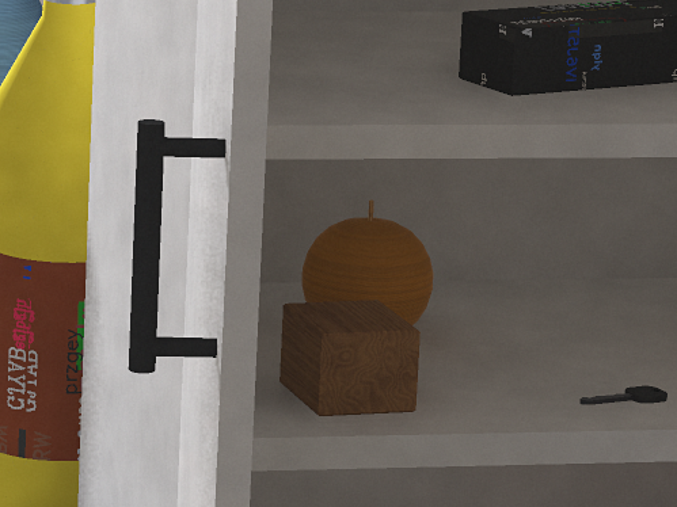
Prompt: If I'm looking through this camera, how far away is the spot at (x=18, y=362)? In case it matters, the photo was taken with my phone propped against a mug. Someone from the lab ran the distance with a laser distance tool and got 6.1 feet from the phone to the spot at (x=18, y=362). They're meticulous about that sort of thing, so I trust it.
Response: 6.1 feet

